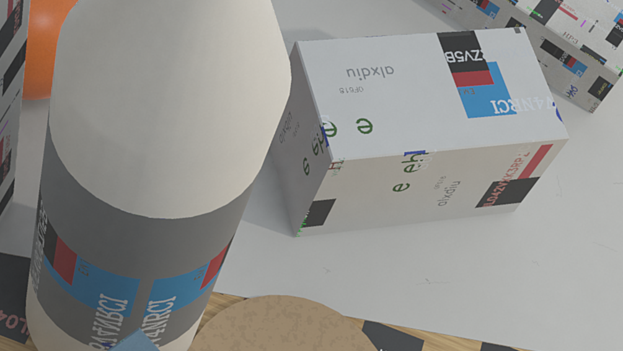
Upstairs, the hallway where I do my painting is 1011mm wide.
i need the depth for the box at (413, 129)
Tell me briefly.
Its depth is about 562mm.

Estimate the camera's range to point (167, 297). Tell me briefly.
Depth: 469mm.

